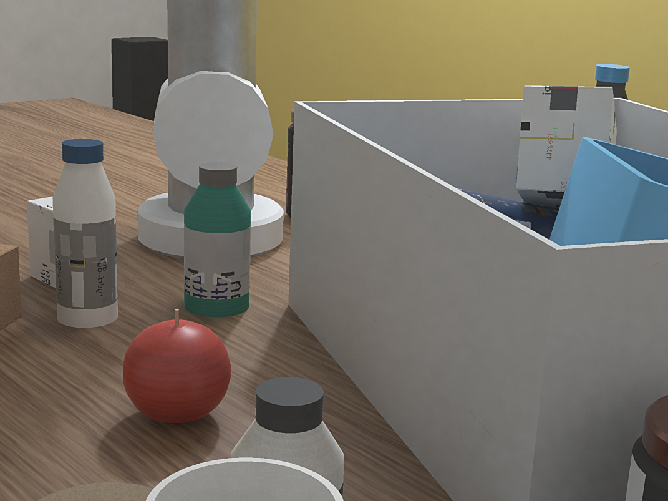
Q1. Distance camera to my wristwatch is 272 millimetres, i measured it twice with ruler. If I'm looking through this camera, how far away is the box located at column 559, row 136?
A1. 725 millimetres.

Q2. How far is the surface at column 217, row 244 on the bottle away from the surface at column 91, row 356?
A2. 133 millimetres.

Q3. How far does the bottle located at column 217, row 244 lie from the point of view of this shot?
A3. 817 millimetres.

